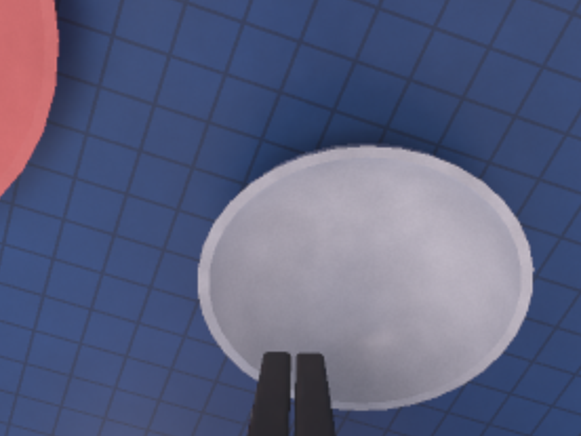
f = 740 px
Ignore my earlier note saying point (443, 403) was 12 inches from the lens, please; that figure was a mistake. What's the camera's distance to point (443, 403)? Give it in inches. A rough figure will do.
10 inches
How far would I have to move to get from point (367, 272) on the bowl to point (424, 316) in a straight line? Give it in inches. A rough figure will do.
1 inch
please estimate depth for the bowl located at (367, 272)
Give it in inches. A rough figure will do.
9 inches
